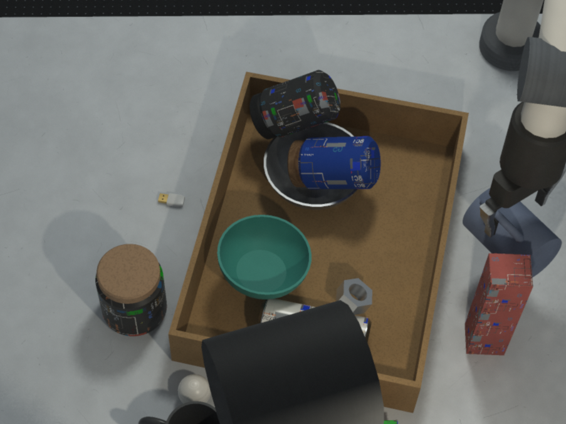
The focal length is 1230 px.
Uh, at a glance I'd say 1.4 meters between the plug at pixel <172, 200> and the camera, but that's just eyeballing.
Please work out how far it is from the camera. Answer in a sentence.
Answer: The plug at pixel <172, 200> sits 1.62 meters from the camera.
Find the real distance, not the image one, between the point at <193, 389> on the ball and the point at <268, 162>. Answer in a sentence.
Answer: Measured in 3D, the distance from the point at <193, 389> on the ball to the point at <268, 162> is 0.33 meters.
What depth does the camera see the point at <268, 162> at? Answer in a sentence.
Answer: The camera is separated from the point at <268, 162> by 1.61 meters.
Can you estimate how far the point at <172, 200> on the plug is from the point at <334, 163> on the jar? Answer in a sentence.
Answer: Measured point to point, the point at <334, 163> on the jar and the point at <172, 200> on the plug are 0.23 meters apart.
